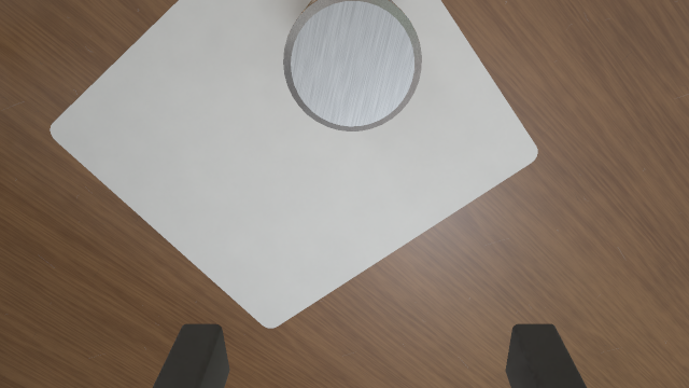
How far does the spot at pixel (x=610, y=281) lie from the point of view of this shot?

It's roughly 0.429 metres from the lens.

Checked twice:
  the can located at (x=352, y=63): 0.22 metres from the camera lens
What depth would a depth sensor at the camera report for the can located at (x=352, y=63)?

Using the given value, 0.22 metres.

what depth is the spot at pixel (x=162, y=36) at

0.33 metres.

